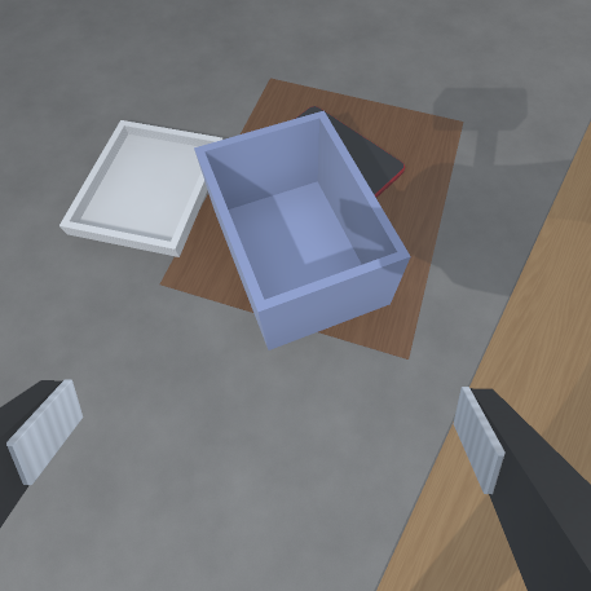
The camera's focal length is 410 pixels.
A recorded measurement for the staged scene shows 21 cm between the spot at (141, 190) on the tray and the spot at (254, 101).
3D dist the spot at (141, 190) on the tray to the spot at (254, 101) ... 21 cm
